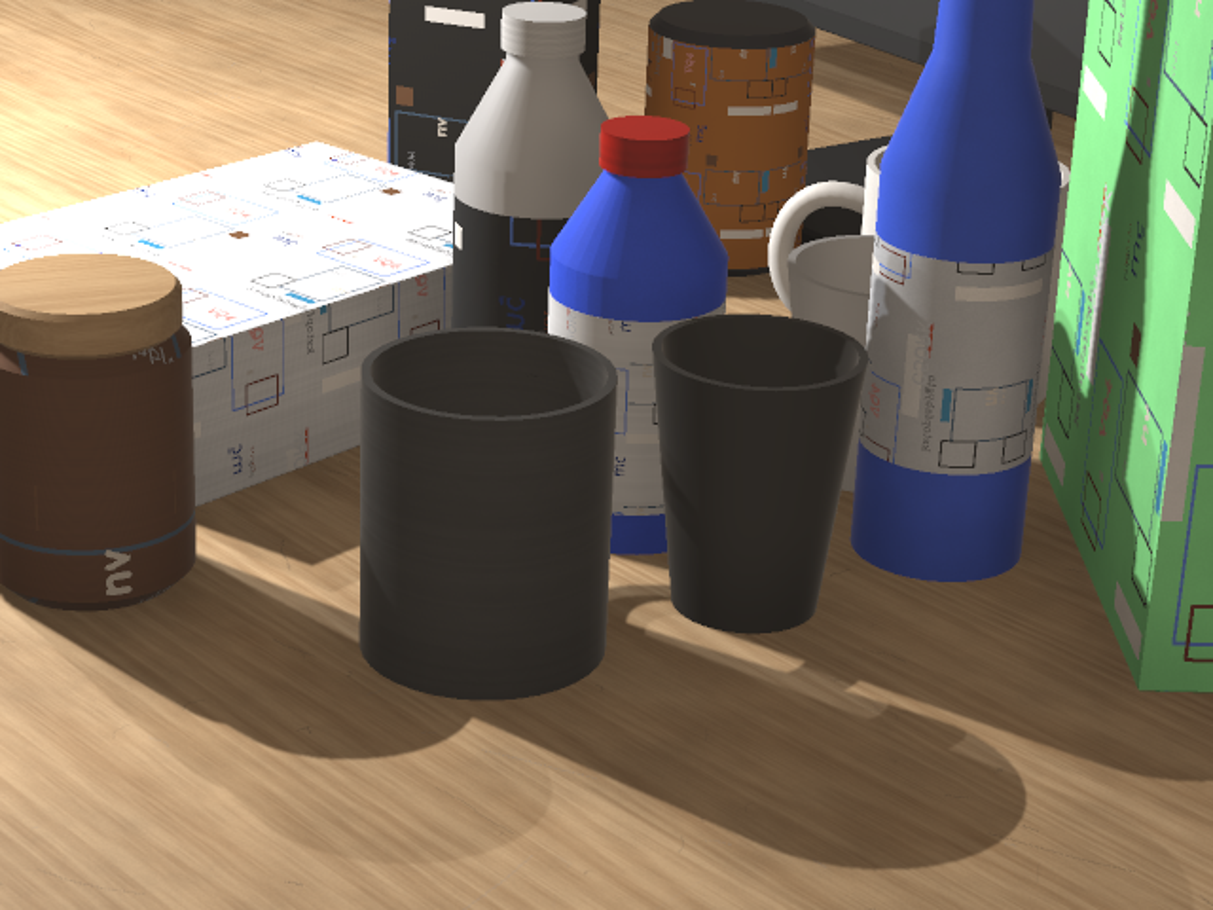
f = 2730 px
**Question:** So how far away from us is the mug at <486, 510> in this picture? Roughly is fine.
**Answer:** Roughly 0.82 m.

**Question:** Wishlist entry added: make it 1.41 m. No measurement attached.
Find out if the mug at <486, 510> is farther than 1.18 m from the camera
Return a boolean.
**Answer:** False

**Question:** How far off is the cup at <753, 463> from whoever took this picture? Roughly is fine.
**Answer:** Depth: 0.86 m.

